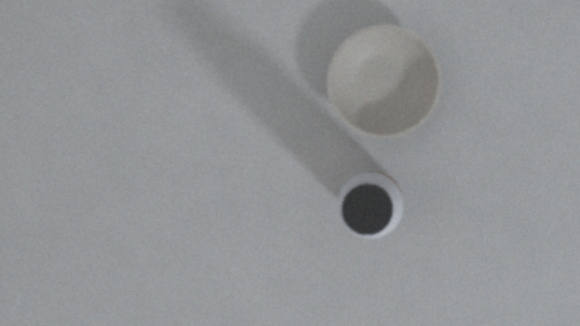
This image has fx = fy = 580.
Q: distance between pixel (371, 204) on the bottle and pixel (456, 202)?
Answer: Close to 133 mm.
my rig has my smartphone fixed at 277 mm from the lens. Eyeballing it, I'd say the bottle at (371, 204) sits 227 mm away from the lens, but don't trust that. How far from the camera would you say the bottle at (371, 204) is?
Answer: 335 mm from the camera.
